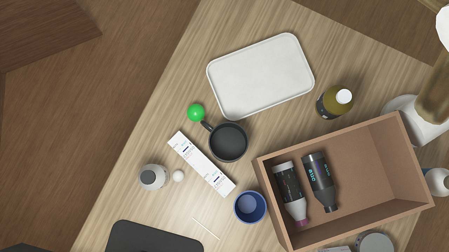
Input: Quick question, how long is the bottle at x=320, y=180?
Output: 13.8 cm
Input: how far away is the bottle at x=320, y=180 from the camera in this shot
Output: 94.5 cm
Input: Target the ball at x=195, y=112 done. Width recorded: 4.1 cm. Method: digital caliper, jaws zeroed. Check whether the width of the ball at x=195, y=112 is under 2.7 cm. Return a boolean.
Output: false
